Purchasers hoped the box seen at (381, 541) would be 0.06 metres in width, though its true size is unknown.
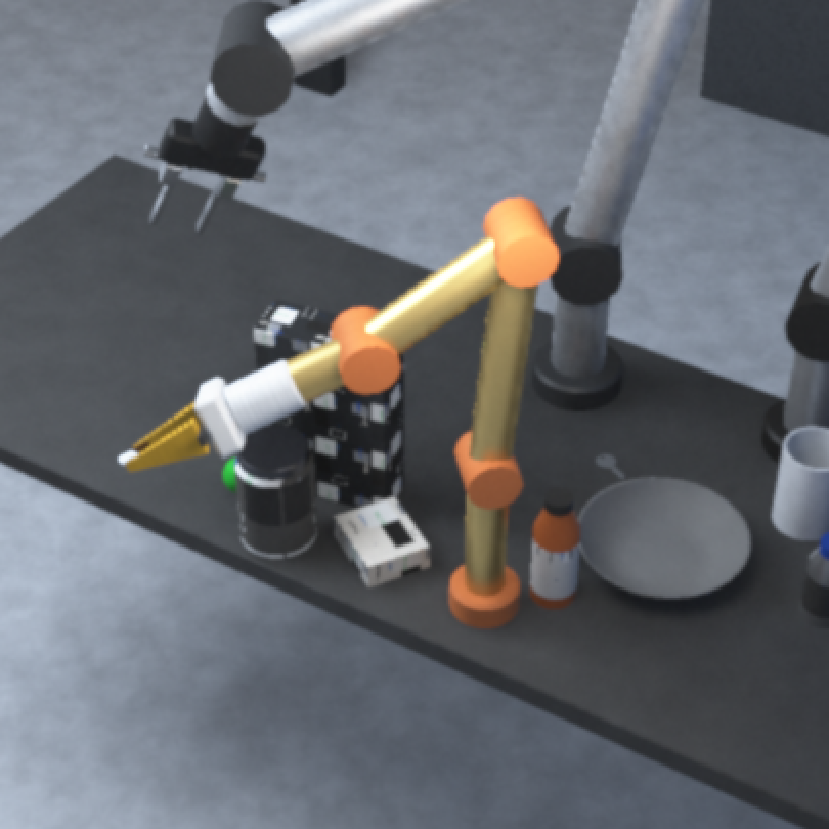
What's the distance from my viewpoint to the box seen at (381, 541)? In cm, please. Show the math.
Real span ≈ 7.9 cm
Edges: (346, 553), (416, 529)
Span in pixels = √((416 − 346)² + (553 − 529)²) = 74 px
Focal length ≈ 1940 px
Depth = focal length × real span / span in pixels = 1940 × 7.9 / 74 = 207.1 cm
